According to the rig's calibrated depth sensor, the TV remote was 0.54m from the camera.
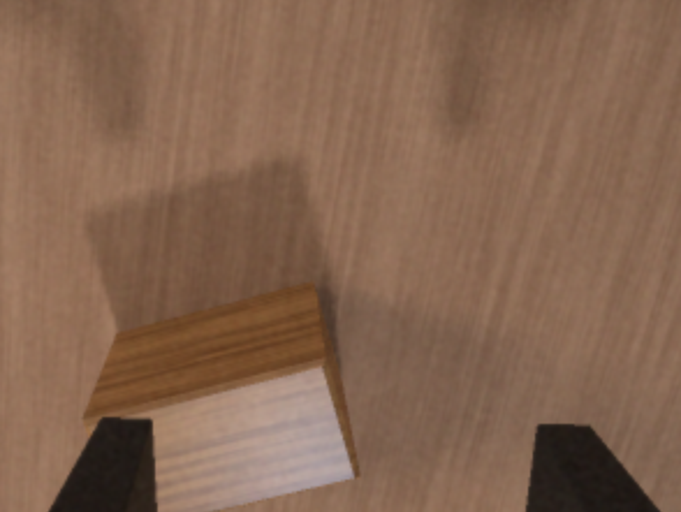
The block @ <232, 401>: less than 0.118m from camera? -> No.
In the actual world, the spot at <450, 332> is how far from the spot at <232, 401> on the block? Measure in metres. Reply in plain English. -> The direct distance between the spot at <232, 401> on the block and the spot at <450, 332> works out to 0.067m.
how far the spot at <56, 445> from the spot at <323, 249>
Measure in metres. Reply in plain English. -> The direct distance between the spot at <56, 445> and the spot at <323, 249> works out to 0.087m.
